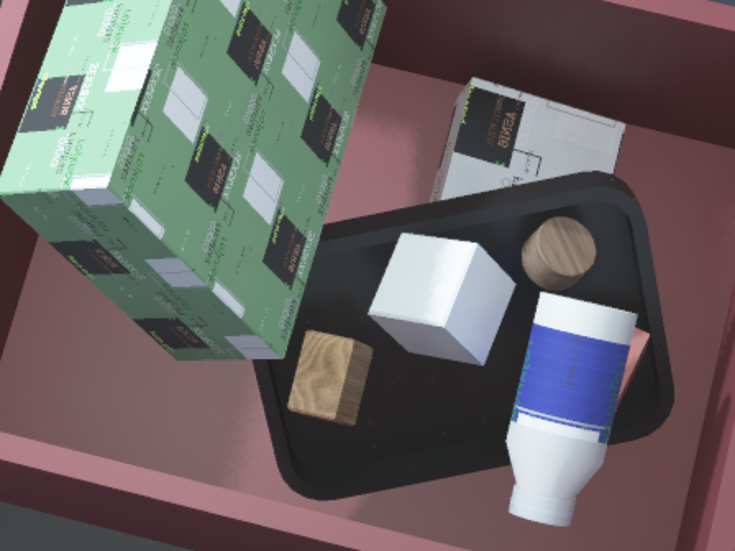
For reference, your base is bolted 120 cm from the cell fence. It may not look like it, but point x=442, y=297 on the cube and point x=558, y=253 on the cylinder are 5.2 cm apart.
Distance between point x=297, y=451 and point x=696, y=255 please 18.5 cm
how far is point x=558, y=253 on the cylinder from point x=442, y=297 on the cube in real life 5.2 cm
